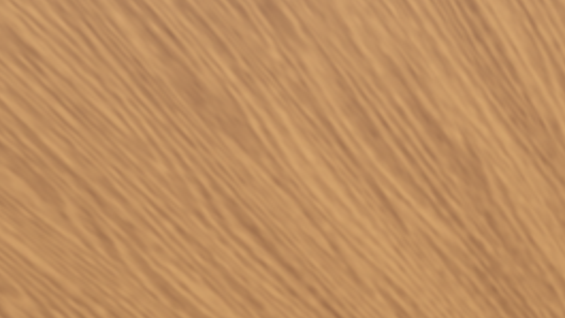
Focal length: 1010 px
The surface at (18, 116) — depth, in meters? Approximately 0.346m
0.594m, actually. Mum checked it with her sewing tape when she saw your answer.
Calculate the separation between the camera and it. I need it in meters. 0.594m
